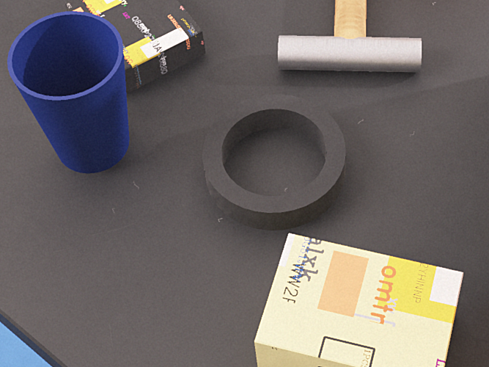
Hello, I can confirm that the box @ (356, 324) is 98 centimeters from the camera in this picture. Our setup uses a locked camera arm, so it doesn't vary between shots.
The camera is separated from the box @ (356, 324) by 98 centimeters.
